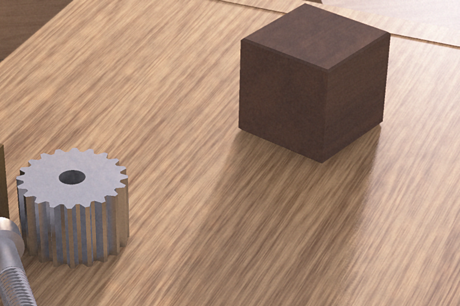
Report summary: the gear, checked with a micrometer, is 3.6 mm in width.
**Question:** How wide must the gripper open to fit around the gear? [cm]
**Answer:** About 3.6 centimetres, going by the photo. Is 3.6 mm a typo?

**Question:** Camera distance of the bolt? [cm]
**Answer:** 44.4 centimetres.

